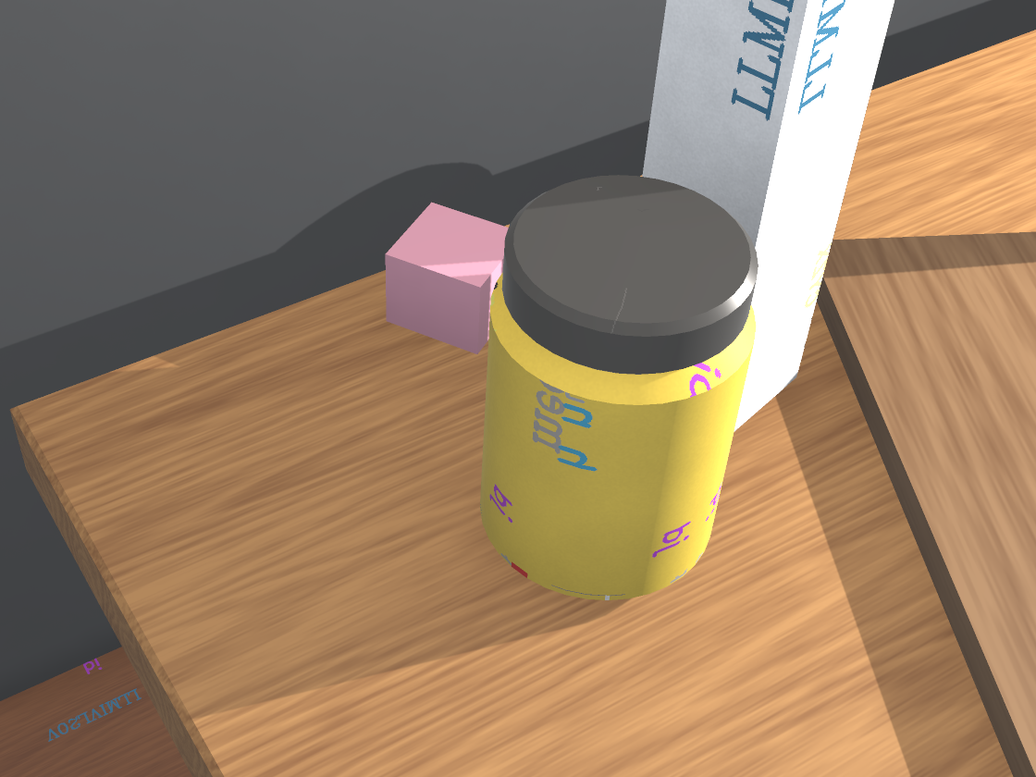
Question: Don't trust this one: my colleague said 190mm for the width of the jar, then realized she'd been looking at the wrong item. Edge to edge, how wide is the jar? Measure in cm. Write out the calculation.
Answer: Distance ≈ 33.5 cm
Edge pixels: (487, 381), (742, 394)
Size in pixels = √((742 - 487)² + (394 - 381)²) = 255 px
Focal length ≈ 1430 px
Physical size = distance × size in pixels / focal length = 33.5 × 255 / 1430 = 6.0 cm
